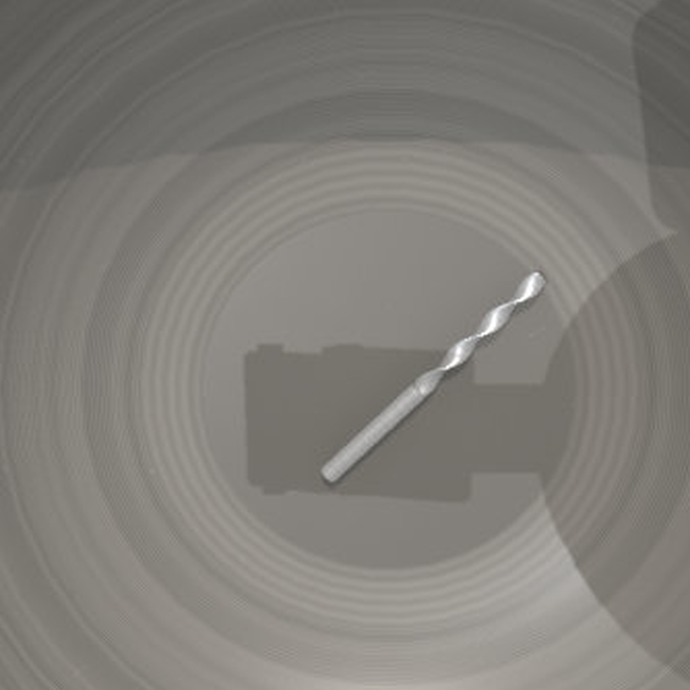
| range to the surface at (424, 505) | 19.3 cm |
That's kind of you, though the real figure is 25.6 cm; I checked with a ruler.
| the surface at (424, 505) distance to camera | 25.6 cm |
